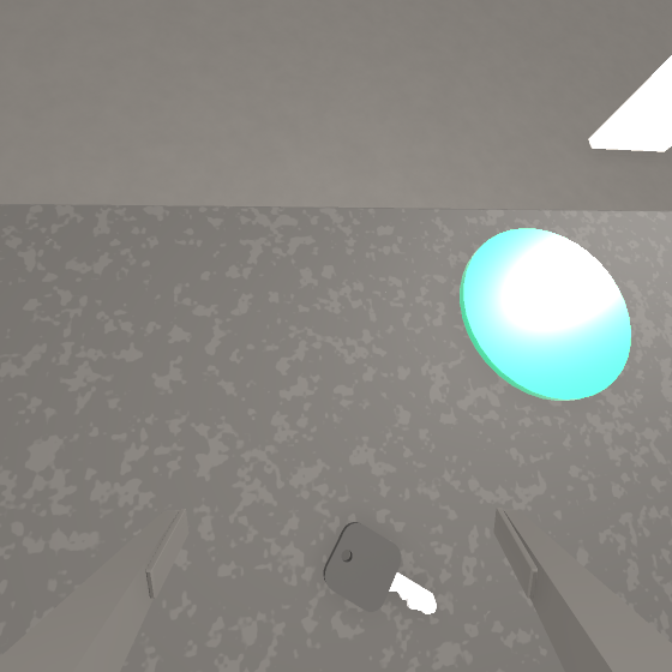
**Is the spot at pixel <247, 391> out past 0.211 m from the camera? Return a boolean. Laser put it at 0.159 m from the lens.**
False

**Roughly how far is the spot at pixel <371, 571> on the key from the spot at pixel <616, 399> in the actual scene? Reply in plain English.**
0.137 m

